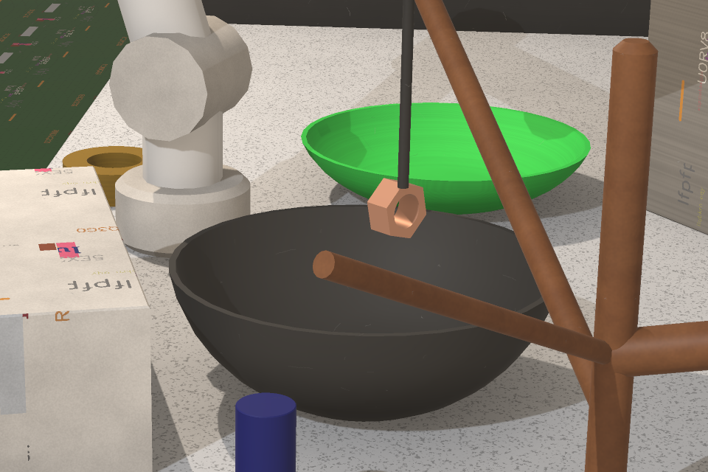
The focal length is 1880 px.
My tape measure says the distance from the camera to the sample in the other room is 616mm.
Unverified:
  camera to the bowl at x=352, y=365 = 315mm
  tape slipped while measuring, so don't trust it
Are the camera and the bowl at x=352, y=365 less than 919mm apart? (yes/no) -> yes
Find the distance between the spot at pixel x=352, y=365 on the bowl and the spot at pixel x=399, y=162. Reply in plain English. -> A string stretched from the spot at pixel x=352, y=365 on the bowl to the spot at pixel x=399, y=162 would measure 198mm.
